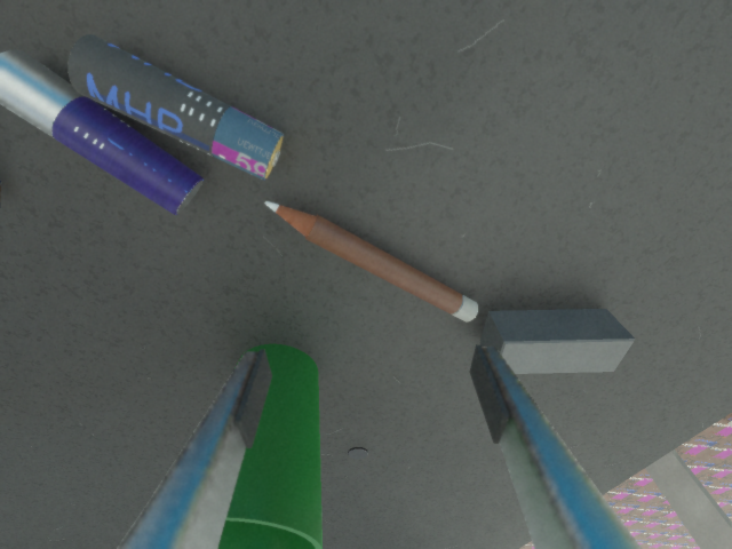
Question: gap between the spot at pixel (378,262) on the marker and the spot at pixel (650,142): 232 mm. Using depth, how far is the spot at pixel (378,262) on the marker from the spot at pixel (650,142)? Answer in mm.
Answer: 232

